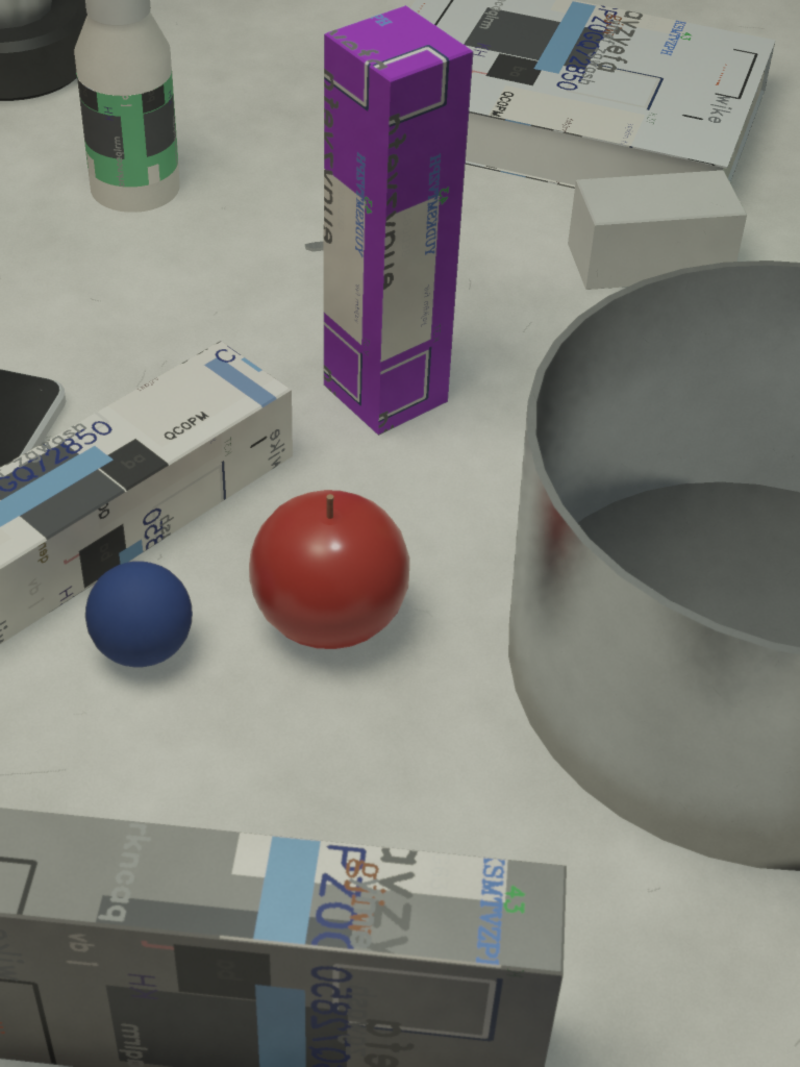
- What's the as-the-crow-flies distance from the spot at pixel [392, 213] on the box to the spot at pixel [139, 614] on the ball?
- 18.4 cm.
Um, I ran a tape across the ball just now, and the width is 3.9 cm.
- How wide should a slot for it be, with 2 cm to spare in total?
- 5.9 cm.
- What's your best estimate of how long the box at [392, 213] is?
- 18 cm.
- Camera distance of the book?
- 88.1 cm.
